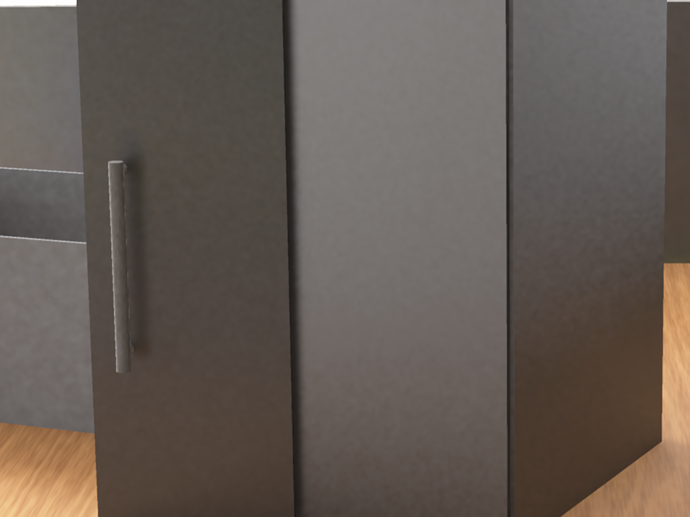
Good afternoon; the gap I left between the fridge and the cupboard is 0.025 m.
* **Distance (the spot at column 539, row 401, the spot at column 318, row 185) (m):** 0.23
